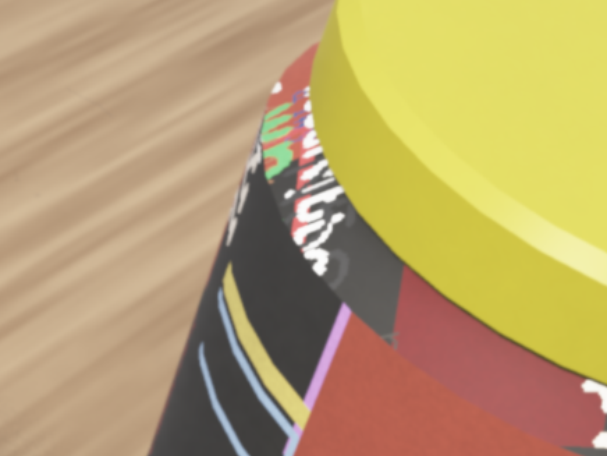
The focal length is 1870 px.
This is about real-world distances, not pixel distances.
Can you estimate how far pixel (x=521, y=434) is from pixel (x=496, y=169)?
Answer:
1.1 inches.
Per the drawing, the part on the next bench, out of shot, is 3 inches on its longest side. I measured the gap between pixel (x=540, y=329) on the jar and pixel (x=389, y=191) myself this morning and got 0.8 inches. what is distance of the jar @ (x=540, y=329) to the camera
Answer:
6.9 inches.
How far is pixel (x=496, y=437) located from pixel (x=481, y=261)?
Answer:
0.7 inches.
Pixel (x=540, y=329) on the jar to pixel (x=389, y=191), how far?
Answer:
0.8 inches.
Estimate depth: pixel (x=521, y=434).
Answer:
7 inches.
